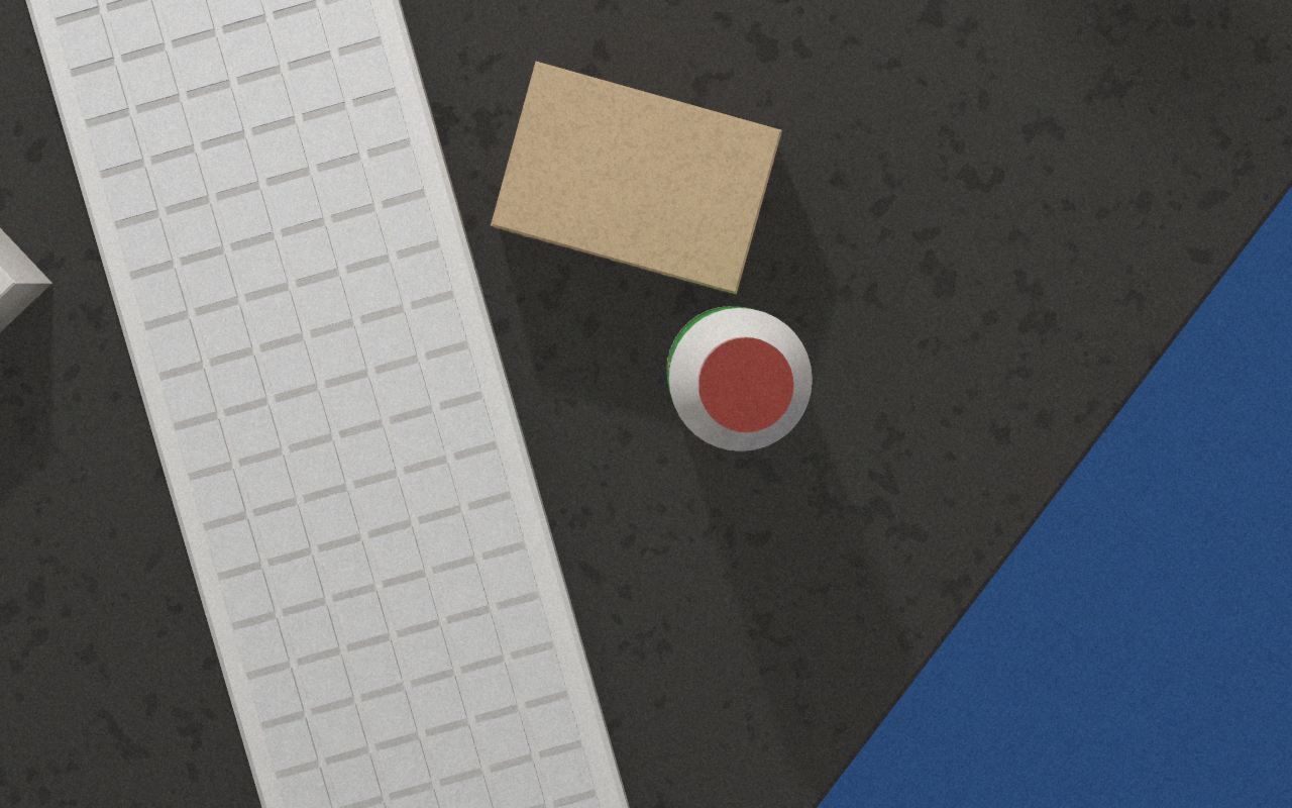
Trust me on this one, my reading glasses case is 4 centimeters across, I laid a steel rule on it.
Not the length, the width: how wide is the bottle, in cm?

approximately 4.7 cm

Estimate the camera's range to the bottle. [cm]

approximately 73 cm

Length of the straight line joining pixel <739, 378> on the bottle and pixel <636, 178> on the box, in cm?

approximately 11 cm

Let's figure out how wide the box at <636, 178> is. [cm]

approximately 5.9 cm

